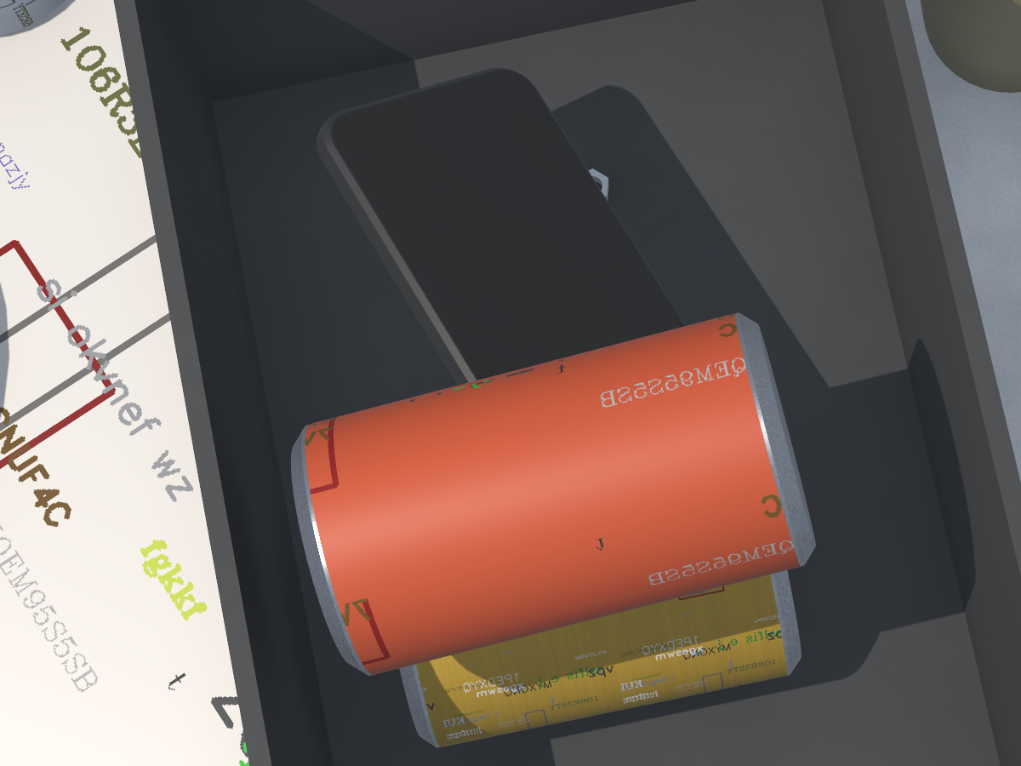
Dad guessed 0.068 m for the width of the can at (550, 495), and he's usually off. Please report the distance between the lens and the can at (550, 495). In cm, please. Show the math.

Actual size ≈ 6.5 cm
Opposite edges: (516, 370), (579, 622)
Apparent size = √((579 − 516)² + (622 − 370)²) = 260 px
Focal length ≈ 3600 px
Depth = focal length × actual size / apparent size = 3600 × 6.5 / 260 = 90.0 cm
